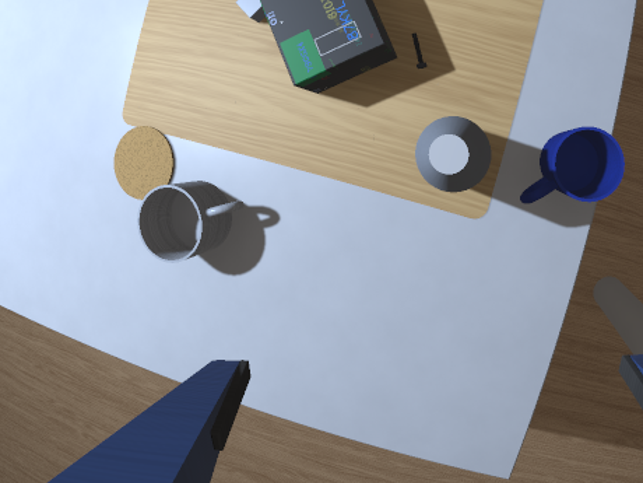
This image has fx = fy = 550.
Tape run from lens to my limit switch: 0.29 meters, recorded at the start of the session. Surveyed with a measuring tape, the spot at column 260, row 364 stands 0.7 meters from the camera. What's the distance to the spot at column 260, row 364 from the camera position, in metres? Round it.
0.7 meters

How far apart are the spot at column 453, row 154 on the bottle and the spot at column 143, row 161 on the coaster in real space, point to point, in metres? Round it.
0.45 meters

